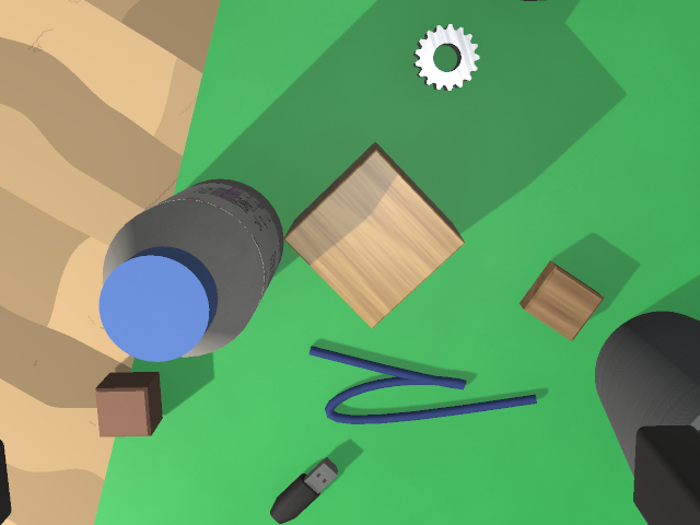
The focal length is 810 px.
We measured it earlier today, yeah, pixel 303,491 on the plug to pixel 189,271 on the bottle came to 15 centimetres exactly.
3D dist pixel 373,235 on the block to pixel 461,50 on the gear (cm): 7.6
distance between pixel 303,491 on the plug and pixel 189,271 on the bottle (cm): 15
